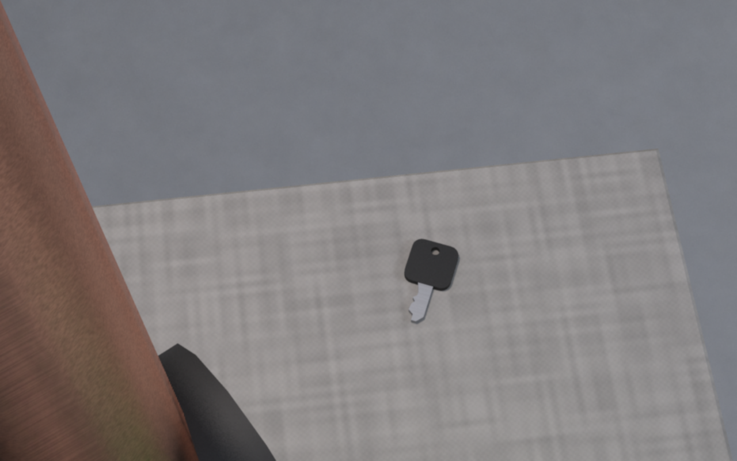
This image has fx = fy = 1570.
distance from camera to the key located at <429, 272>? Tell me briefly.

71.3 centimeters, roughly.

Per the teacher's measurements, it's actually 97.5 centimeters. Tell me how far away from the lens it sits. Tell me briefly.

The stated value is 97.5 centimeters.

